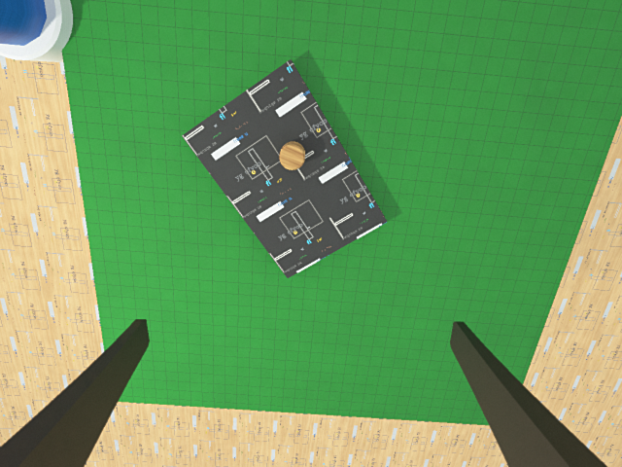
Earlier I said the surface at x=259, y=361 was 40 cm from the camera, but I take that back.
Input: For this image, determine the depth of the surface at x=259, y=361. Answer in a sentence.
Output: Relative to the camera, the surface at x=259, y=361 sits at a depth of 50 cm.
